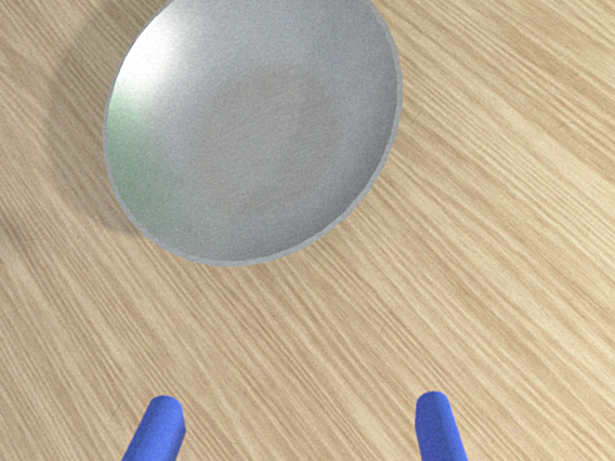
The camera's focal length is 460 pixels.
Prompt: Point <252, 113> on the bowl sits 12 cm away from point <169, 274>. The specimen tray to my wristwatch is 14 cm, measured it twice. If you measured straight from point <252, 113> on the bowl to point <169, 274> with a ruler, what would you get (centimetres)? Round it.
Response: 12

